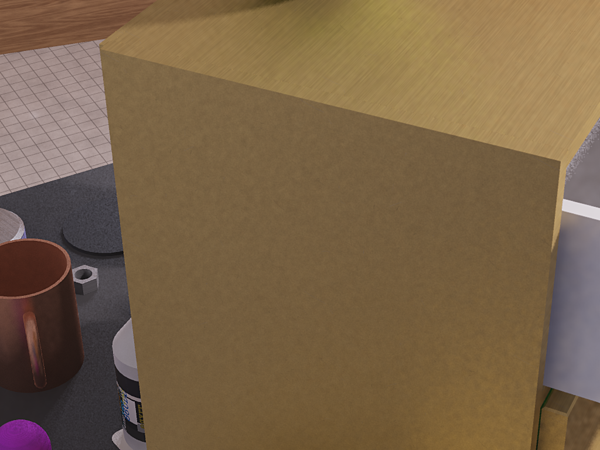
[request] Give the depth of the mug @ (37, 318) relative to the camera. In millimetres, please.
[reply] 1135 millimetres
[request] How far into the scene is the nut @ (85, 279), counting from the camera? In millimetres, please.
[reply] 1283 millimetres
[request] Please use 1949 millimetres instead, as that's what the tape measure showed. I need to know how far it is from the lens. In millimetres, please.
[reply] 1949 millimetres
